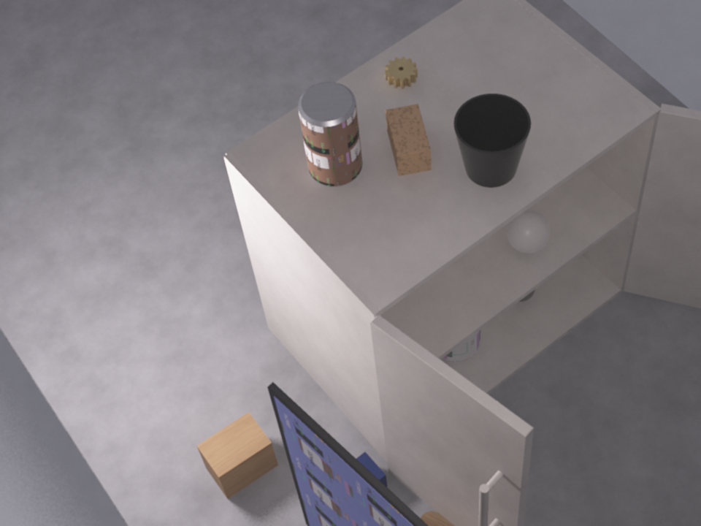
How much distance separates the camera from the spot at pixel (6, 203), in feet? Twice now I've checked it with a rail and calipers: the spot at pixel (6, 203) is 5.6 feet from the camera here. 5.6
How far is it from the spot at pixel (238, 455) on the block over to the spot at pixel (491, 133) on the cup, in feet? 1.5
